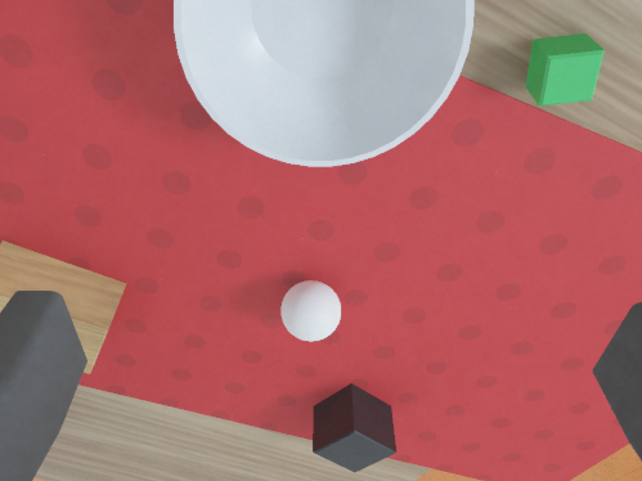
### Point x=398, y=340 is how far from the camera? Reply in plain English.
It's about 398 millimeters away.

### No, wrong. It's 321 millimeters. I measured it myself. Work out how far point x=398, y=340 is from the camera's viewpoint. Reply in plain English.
The answer is 321 millimeters.

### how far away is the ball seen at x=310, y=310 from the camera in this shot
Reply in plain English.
It's 265 millimeters away.

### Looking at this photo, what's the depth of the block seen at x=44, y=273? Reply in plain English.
That's 267 millimeters.

